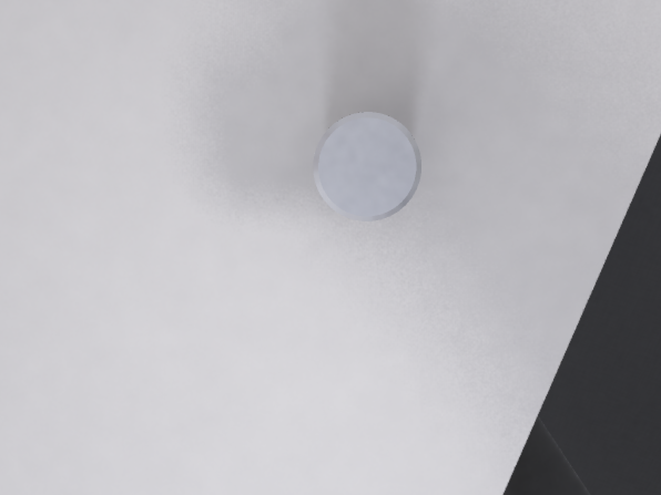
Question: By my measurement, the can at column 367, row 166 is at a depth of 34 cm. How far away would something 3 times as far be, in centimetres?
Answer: 102cm

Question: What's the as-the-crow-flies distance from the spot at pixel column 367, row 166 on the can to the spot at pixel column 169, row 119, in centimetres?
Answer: ~21.2cm

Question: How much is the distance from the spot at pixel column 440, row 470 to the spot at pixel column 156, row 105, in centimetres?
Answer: ~43.8cm

